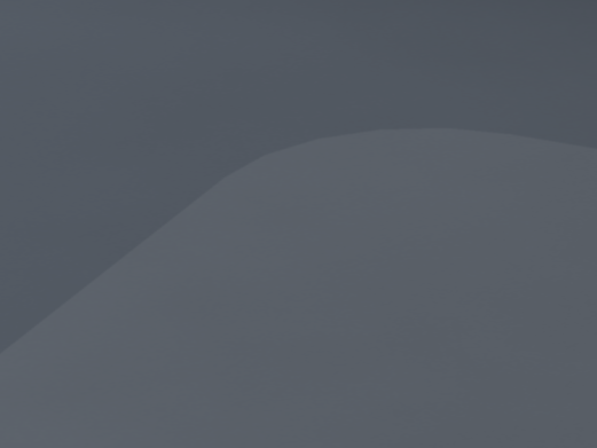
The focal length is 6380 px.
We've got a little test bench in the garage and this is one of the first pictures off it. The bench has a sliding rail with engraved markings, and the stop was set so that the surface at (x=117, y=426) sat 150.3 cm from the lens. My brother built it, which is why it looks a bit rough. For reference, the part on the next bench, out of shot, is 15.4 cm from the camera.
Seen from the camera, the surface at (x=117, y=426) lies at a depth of 150.3 cm.
